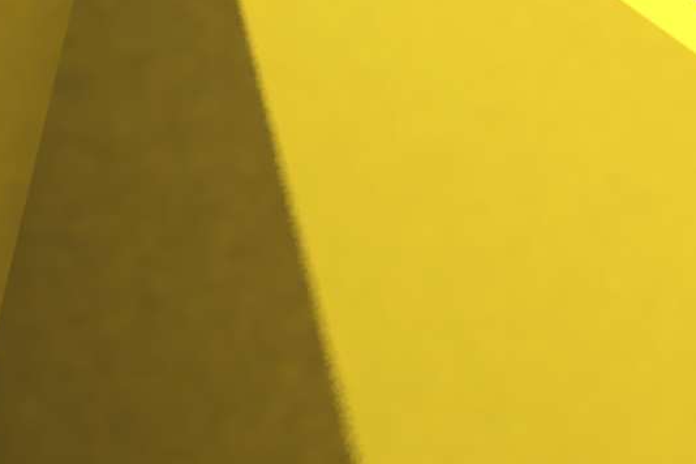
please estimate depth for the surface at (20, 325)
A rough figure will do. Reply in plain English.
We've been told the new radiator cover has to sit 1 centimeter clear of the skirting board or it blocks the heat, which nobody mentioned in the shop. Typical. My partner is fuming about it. I'd estimate 35 centimeters.
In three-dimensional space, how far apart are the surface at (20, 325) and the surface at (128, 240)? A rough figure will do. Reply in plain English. I'd say 4 centimeters.
